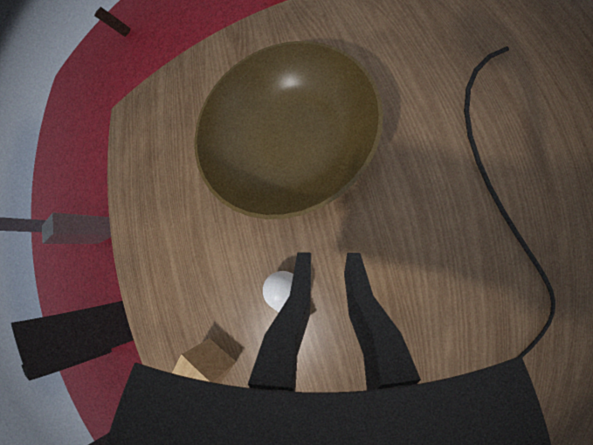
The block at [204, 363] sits 18.7 cm from the camera.
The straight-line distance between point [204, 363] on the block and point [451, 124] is 30 cm.
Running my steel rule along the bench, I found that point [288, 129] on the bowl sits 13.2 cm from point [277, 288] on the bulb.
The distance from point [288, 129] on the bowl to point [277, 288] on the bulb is 13.2 cm.
